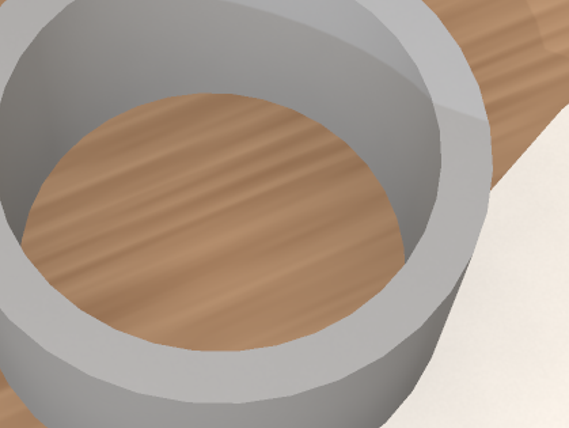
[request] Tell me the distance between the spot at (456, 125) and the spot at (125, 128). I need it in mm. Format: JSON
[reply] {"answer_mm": 81}
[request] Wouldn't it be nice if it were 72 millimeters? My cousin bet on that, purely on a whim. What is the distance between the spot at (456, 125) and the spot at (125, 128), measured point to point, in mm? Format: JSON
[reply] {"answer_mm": 81}
